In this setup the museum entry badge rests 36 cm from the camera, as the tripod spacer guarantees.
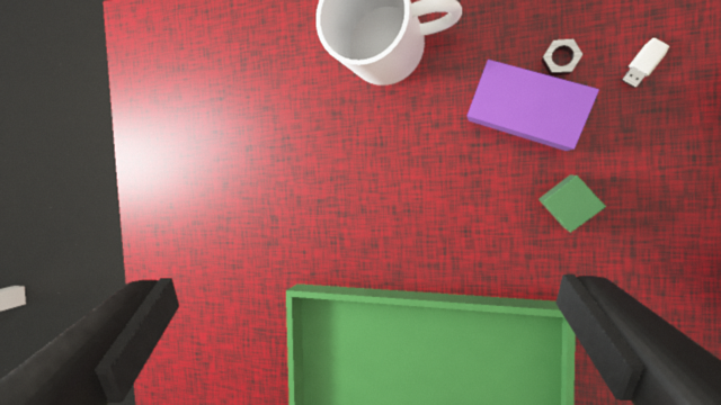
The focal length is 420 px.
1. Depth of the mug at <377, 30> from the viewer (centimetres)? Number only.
39.5
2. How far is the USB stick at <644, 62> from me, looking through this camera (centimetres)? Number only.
33
